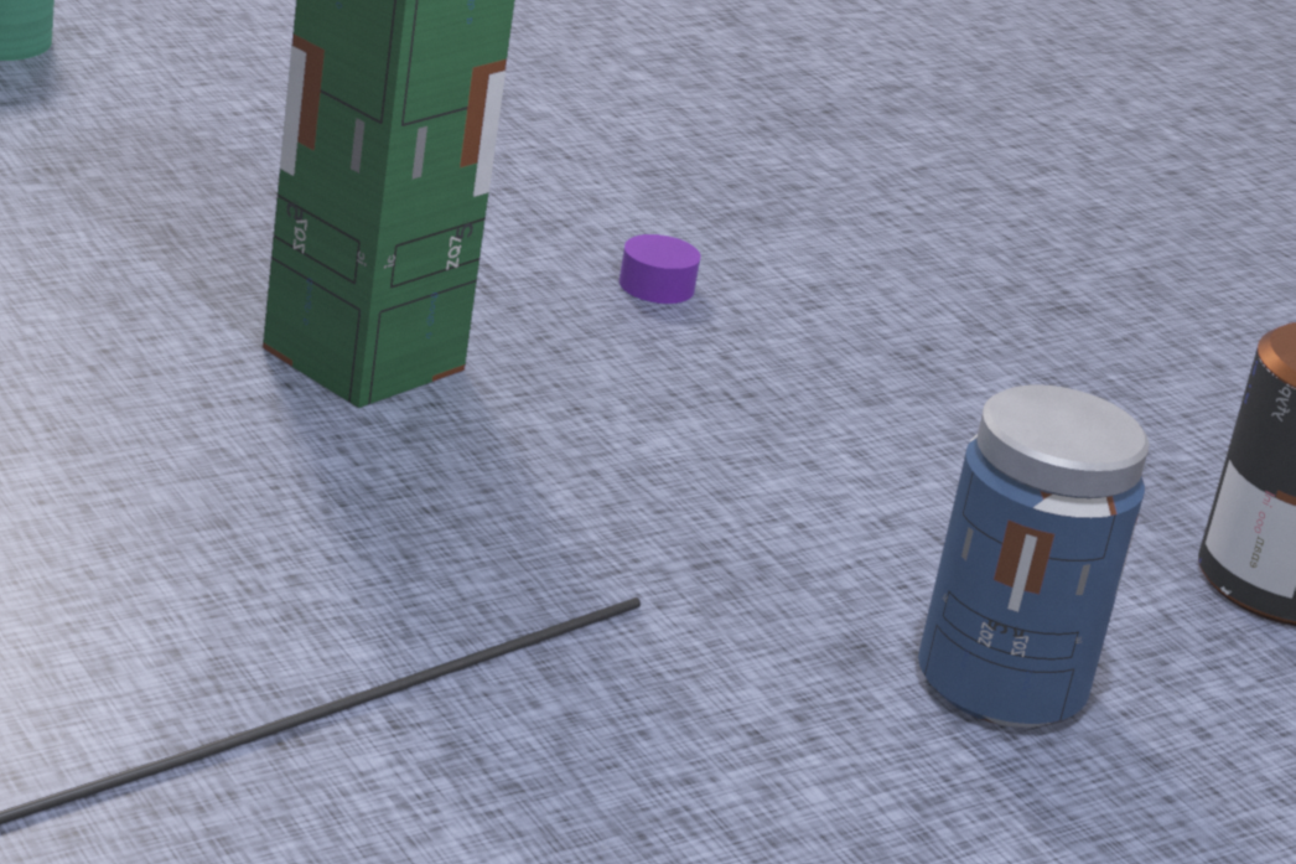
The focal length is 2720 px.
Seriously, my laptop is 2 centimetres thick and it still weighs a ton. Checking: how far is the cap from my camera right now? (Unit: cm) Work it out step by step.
True span ~ 3.7 cm
Endpoints: (622, 262), (697, 275)
Apparent span = sqrt((697 - 622)**2 + (275 - 262)**2) = 76 px
Distance = focal length * true span / apparent span = 2720 * 3.7 / 76 = 132.4 cm
